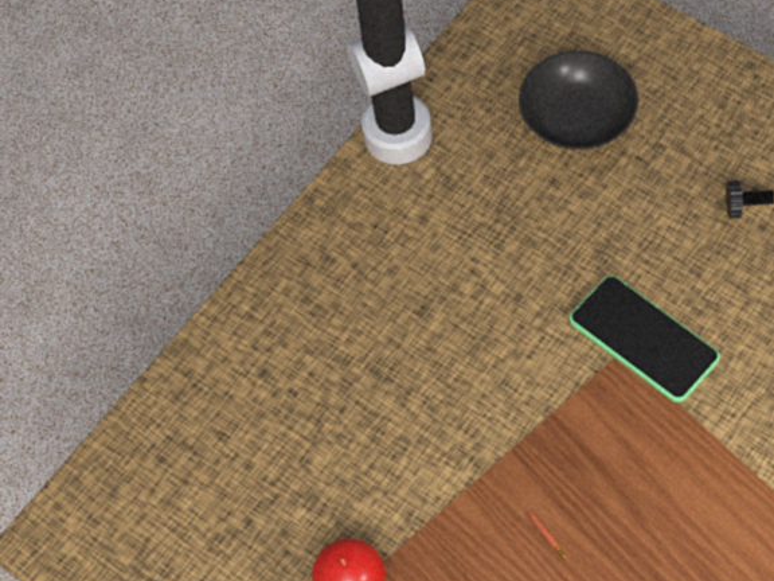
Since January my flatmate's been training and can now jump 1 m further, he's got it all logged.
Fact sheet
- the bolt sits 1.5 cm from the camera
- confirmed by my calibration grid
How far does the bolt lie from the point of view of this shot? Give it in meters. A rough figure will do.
It looks closer to 1.5 m, so I'd double-check that 1.5 cm.
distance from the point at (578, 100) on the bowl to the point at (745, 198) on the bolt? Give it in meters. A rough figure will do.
about 0.2 m
